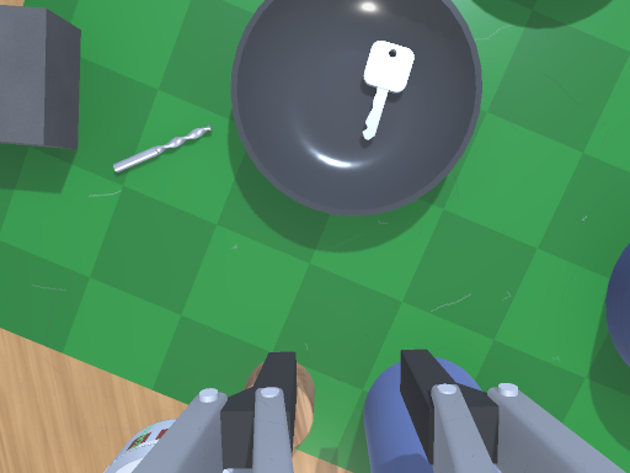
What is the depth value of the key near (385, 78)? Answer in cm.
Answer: about 24.3 centimeters
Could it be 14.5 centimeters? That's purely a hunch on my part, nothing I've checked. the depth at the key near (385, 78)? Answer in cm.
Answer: about 24.3 centimeters
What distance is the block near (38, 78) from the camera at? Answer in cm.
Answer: about 22.7 centimeters
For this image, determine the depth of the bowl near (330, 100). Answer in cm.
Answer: about 25.1 centimeters
